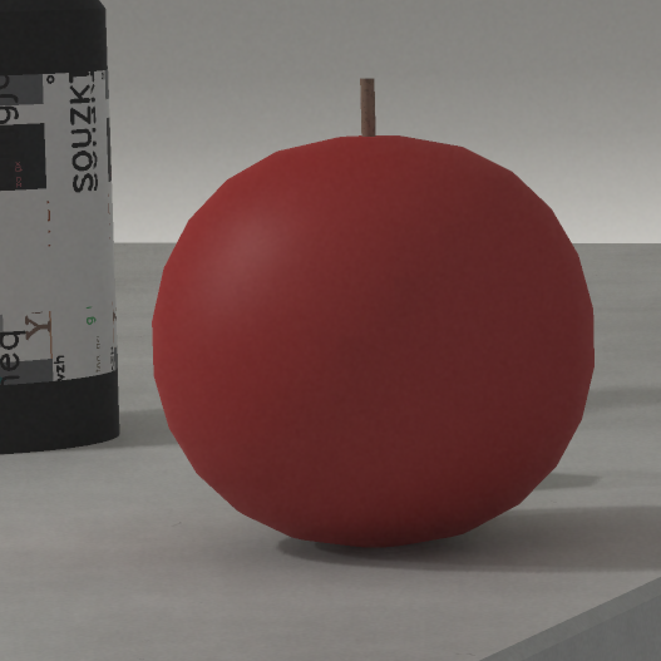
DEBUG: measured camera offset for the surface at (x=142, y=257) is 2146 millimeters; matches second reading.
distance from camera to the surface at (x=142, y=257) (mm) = 2146
